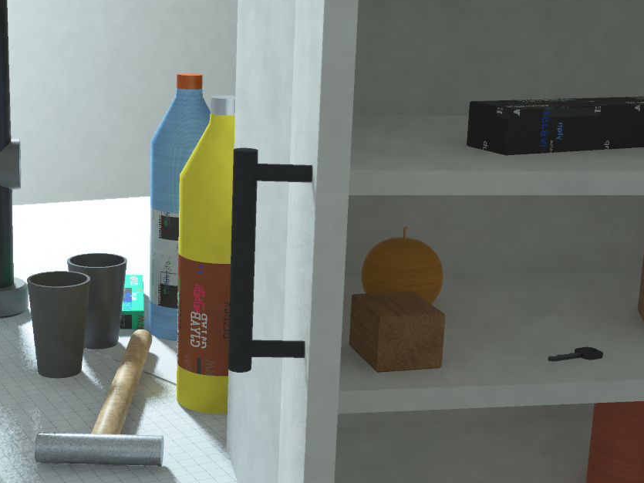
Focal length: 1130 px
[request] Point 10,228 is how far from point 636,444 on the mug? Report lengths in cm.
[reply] 82.7
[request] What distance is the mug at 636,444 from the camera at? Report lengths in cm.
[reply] 91.9
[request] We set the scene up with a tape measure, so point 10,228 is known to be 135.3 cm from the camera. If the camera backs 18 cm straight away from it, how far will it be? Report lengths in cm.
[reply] 153.3
